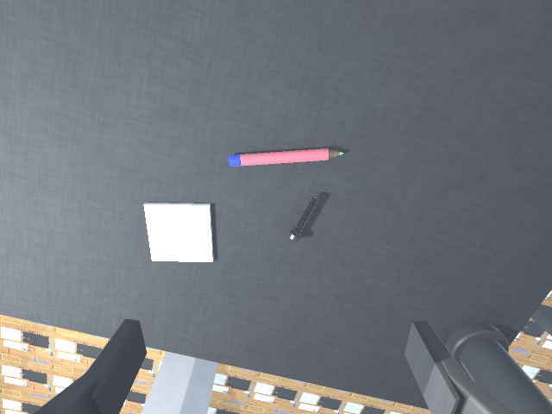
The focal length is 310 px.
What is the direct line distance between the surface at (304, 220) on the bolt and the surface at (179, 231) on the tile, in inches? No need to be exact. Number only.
7
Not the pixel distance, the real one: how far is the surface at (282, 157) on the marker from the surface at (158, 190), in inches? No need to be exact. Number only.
7
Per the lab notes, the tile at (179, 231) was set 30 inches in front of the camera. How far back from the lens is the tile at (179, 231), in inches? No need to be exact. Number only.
30
